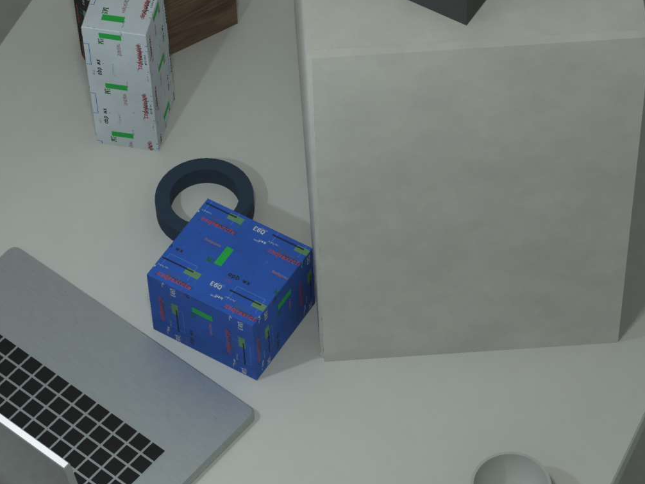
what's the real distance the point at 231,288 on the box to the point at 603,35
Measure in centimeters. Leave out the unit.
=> 53
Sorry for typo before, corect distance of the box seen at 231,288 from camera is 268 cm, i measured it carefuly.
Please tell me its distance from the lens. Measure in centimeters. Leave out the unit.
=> 268
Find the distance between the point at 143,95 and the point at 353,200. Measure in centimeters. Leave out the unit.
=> 39
